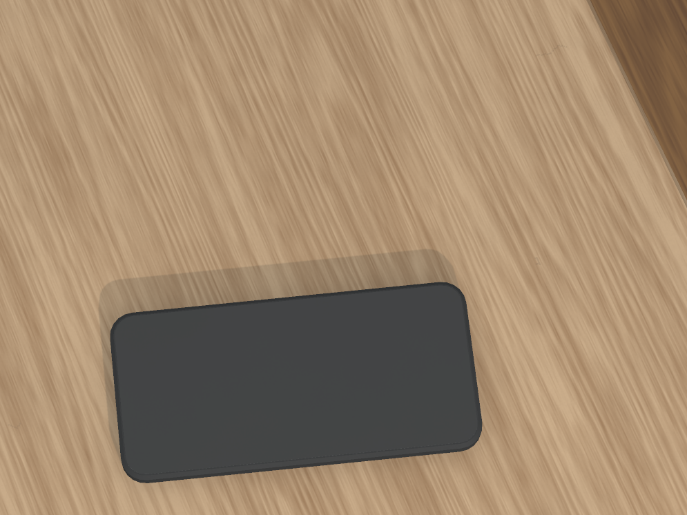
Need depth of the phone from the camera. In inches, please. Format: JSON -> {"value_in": 45.5}
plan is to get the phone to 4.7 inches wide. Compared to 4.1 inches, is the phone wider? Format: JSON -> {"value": false}
